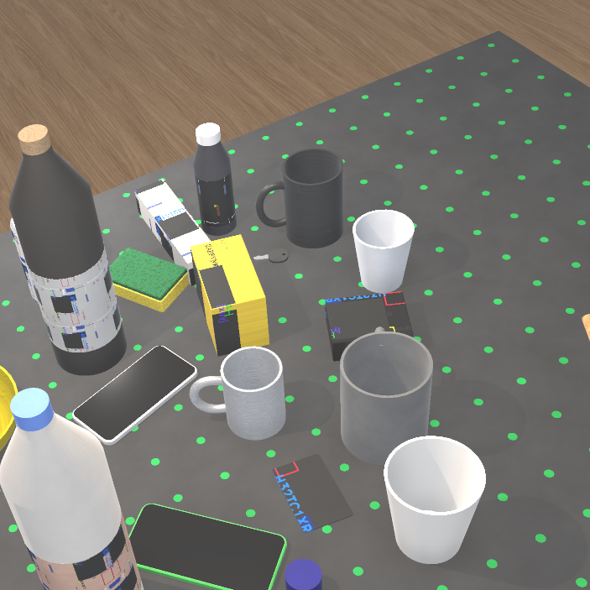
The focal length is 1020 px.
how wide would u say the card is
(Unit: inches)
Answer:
2.1
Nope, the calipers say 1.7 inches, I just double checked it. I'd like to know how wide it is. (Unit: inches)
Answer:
1.7
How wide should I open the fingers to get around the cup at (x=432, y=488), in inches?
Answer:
2.8
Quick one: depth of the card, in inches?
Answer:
34.1
